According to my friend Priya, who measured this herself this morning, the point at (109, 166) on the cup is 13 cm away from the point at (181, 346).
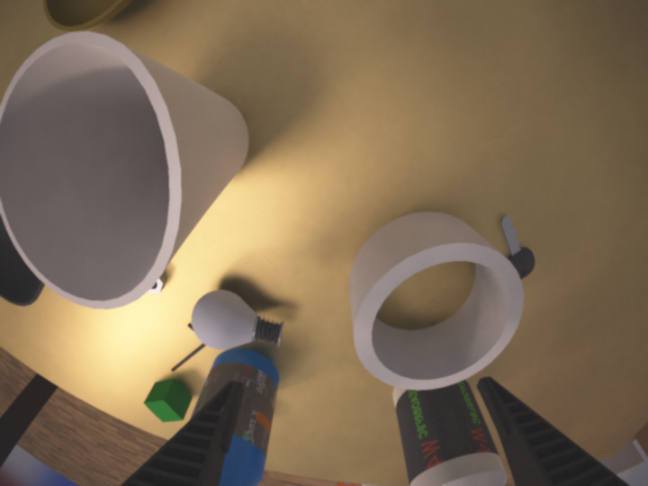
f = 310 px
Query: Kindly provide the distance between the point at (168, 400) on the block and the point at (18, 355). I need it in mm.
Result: 231
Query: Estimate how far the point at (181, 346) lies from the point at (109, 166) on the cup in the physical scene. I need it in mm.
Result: 130
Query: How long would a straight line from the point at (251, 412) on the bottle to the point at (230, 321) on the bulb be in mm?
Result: 50
